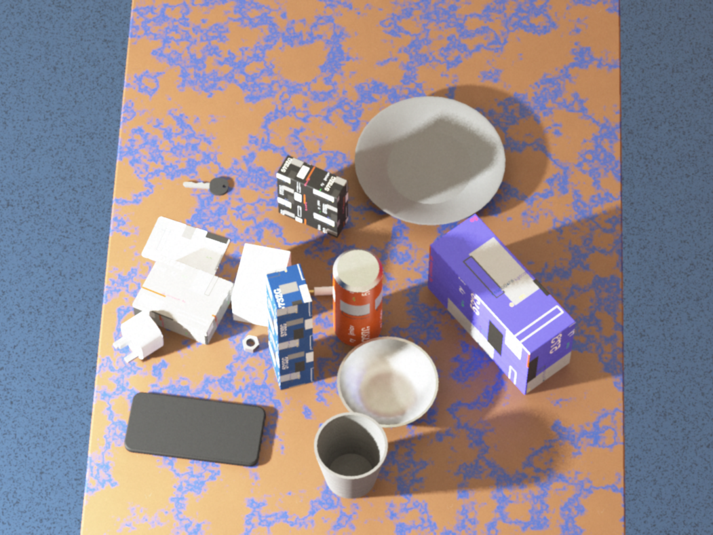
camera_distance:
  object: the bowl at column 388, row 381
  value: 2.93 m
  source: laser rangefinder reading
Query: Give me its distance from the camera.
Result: 2.93 m
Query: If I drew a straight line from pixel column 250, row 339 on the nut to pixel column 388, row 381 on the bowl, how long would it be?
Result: 0.16 m
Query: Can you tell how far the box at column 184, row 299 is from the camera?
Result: 2.95 m
